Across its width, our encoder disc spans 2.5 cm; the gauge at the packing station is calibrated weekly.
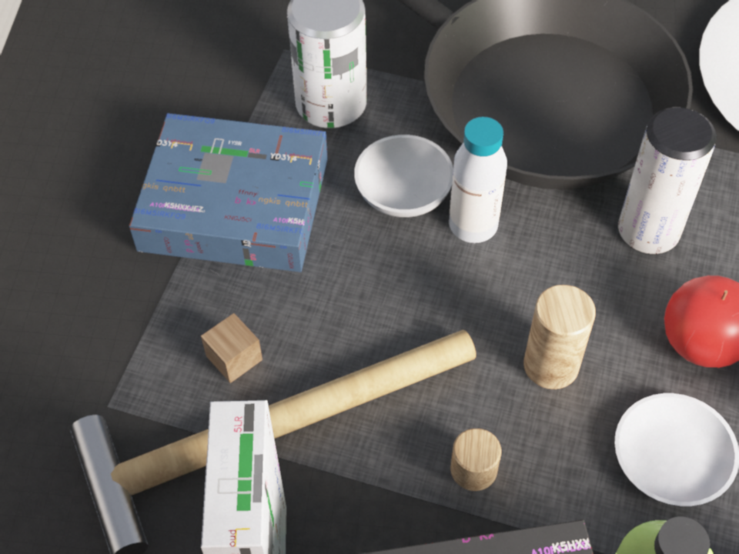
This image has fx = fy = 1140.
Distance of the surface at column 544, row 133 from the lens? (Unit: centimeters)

About 104.5 cm from the camera.

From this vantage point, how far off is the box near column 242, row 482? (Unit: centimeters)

67.7 cm, roughly.

